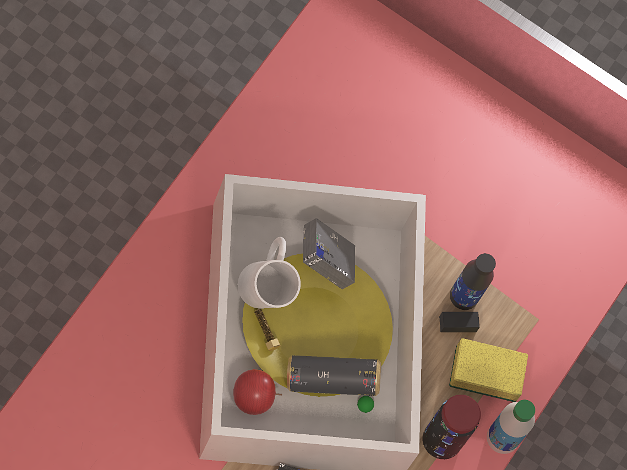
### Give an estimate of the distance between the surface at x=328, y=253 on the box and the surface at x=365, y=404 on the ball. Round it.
About 0.2m.

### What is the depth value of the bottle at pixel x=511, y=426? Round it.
About 4.2m.

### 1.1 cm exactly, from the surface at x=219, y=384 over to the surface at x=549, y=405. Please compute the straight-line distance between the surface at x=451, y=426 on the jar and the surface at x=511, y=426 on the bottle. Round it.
About 0.1m.

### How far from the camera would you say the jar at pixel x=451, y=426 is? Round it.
About 4.2m.

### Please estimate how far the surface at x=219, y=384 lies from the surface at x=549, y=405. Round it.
1.1 cm can't be right. It looks like about 1.1m.

